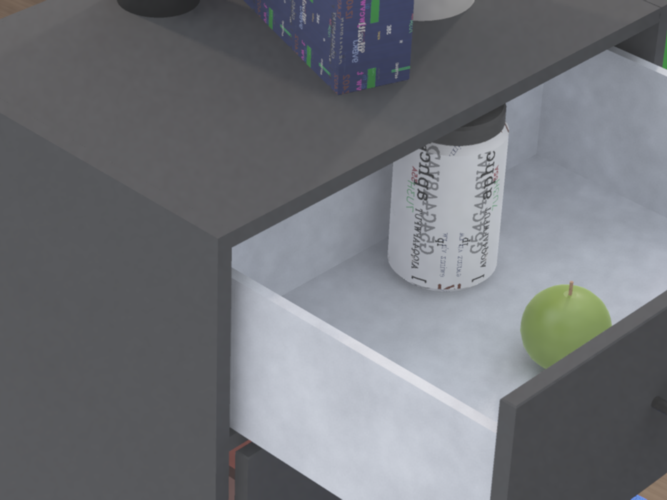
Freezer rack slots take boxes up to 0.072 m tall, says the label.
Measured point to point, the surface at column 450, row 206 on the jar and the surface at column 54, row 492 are 0.35 m apart.
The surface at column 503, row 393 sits 1.47 m from the camera.
